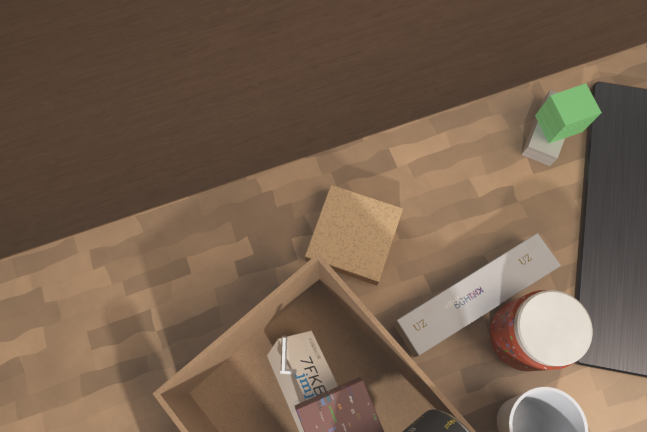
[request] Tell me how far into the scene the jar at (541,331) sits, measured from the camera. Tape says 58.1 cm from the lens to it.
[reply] 58.1 cm
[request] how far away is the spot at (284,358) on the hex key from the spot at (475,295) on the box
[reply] 21.7 cm
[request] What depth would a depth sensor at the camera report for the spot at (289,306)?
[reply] 68.7 cm
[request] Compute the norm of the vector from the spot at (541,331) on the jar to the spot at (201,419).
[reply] 35.2 cm
